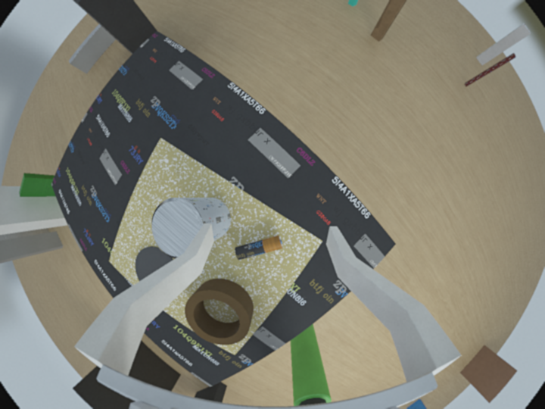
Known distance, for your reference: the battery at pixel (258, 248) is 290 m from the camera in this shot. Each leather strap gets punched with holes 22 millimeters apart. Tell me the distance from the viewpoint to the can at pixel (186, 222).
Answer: 190 millimeters.
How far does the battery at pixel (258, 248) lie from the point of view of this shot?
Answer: It looks closer to 290 millimeters, so I'd double-check that 290 m.
